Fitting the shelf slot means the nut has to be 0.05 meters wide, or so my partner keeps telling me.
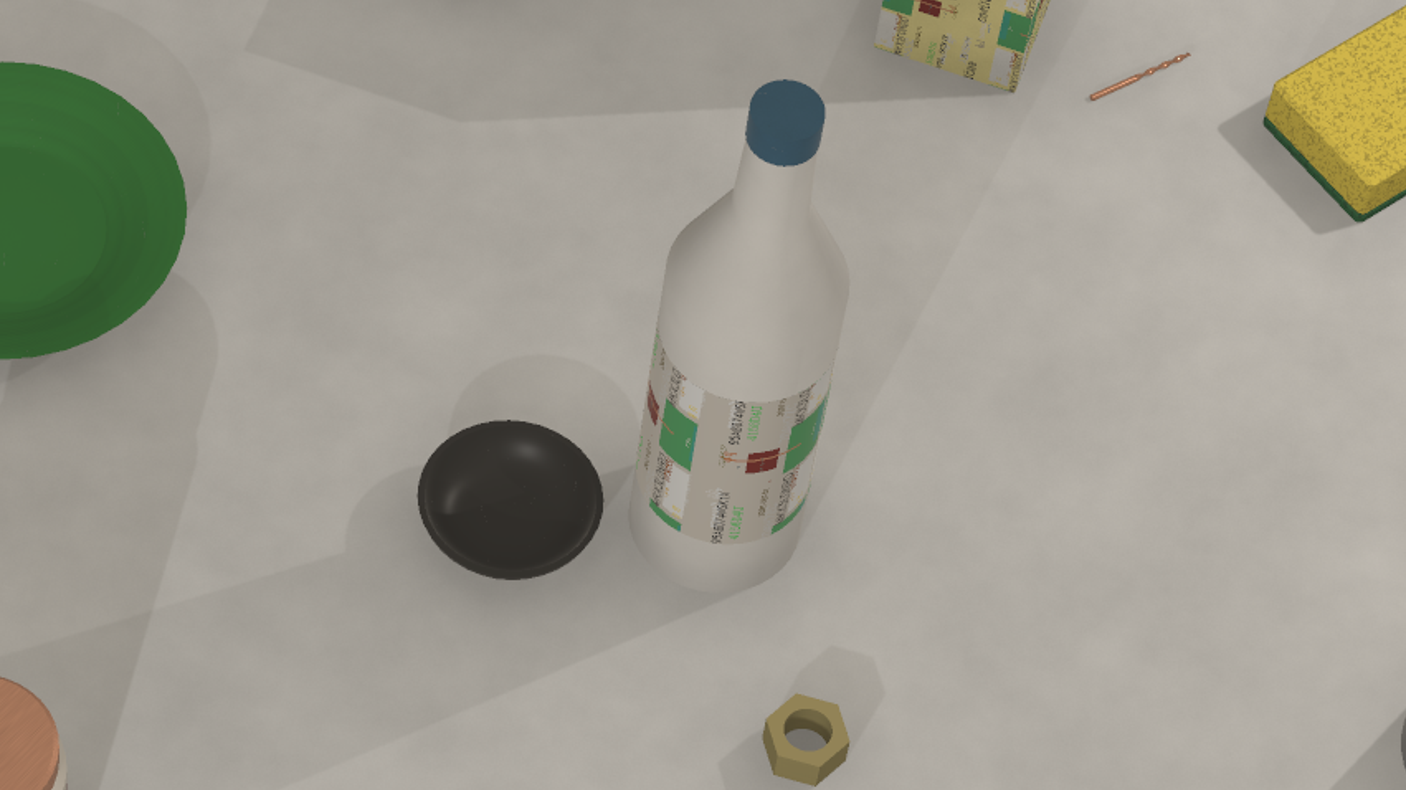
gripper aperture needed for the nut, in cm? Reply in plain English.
In reality, the nut is 4 cm wide.
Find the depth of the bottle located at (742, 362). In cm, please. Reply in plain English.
The camera depth at the bottle located at (742, 362) is 217 cm.
